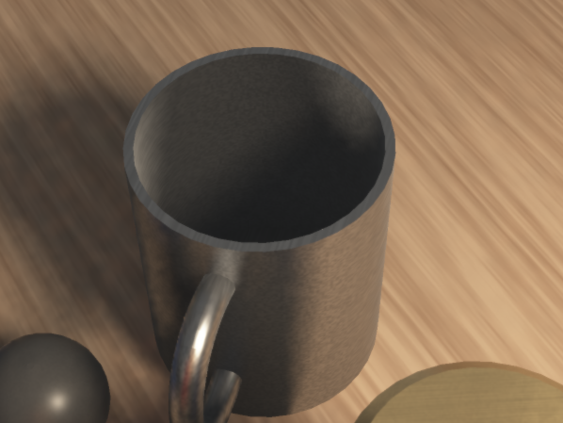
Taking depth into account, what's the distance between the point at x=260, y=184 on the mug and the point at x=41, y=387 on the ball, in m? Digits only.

0.11

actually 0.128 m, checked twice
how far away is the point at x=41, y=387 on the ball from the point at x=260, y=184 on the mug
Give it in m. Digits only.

0.128

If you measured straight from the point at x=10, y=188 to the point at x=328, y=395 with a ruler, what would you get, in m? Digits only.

0.178

